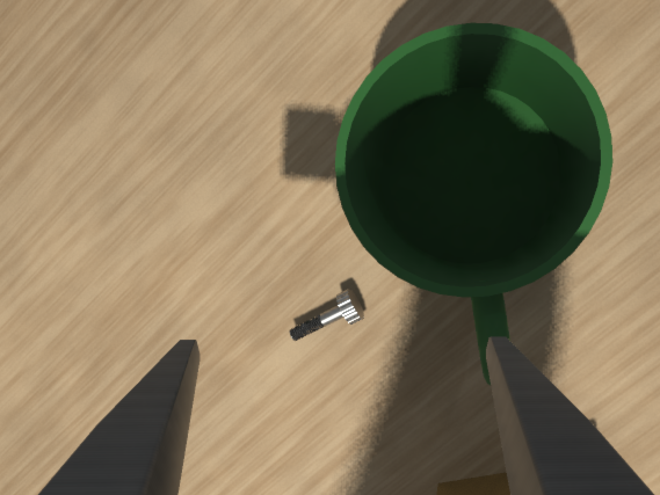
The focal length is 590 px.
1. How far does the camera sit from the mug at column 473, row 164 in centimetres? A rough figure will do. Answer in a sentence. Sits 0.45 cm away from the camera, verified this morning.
About 24 cm, going by the photo. Is 0.45 cm a typo?
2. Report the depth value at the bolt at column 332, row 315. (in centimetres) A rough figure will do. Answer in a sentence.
The depth is 25 cm.
